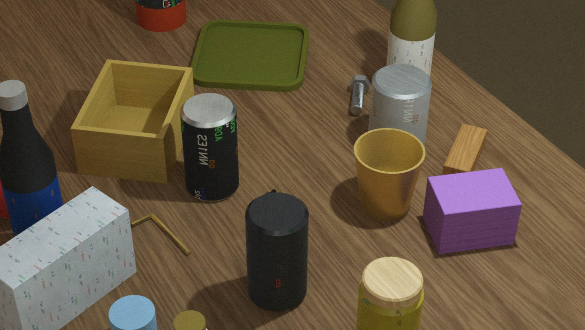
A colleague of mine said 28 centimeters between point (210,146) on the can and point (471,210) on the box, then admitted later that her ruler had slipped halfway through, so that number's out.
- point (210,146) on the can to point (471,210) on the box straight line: 30.8 centimeters
